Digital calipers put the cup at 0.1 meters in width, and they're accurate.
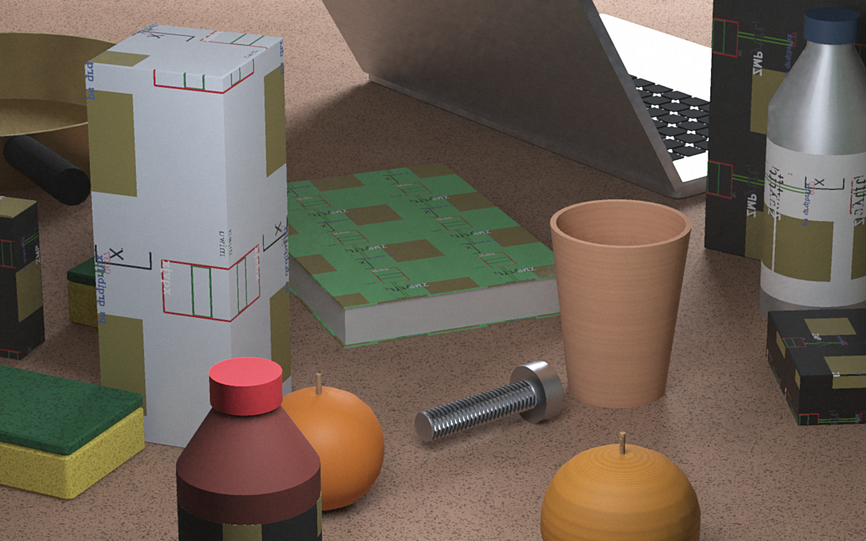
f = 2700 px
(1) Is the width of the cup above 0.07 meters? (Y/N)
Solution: Y
